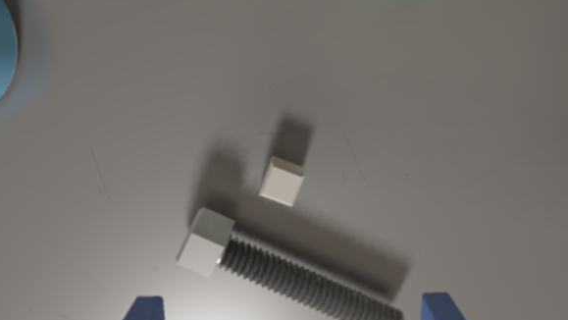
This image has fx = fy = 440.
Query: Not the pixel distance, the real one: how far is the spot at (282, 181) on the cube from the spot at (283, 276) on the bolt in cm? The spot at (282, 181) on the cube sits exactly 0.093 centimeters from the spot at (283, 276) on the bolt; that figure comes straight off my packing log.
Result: About 5.2 centimeters, going by the photo. Is 0.093 centimeters a typo?
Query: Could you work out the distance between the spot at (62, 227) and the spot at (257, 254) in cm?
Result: roughly 11.3 centimeters
